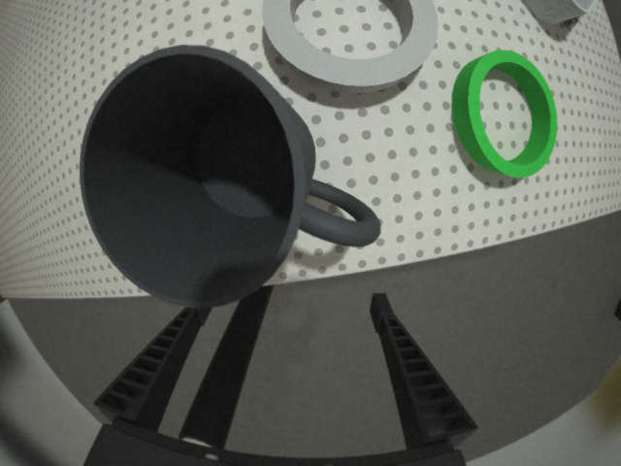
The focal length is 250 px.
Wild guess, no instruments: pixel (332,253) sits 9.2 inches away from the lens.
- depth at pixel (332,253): 7.5 inches
